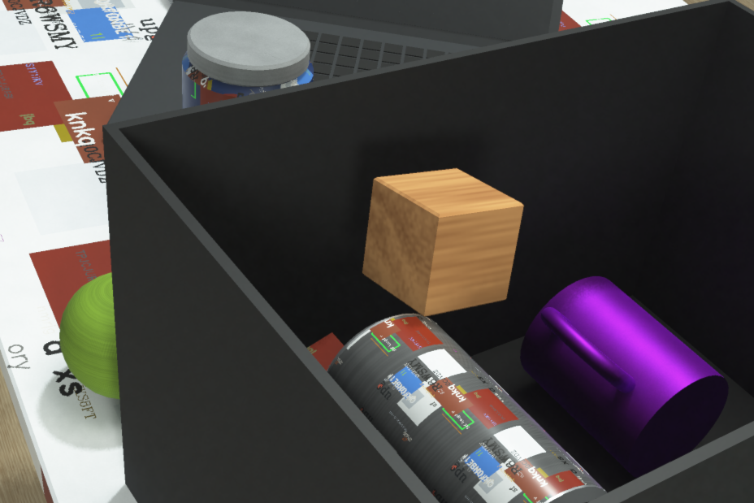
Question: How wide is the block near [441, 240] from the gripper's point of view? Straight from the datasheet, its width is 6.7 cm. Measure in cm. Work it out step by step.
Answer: True size = 6.7 cm (as stated)
Answer: 6.7 cm
